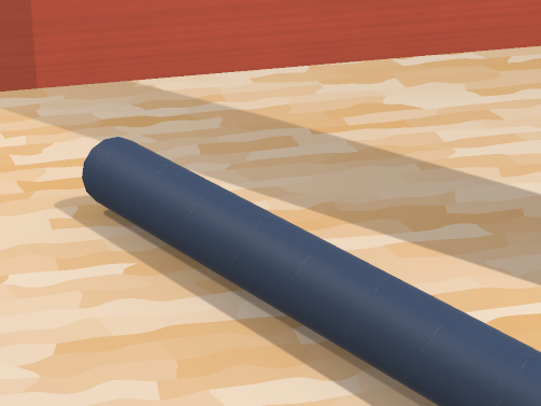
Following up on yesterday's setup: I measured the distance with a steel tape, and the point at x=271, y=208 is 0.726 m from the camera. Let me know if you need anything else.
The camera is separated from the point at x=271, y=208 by 0.726 m.
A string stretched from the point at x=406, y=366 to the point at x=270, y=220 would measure 0.104 m.
